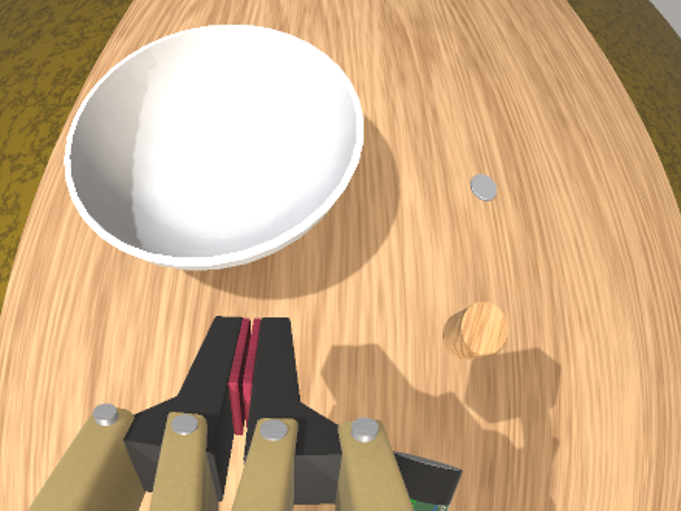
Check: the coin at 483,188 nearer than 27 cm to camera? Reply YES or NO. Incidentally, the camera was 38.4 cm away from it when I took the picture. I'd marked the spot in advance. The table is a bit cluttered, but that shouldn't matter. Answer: NO.
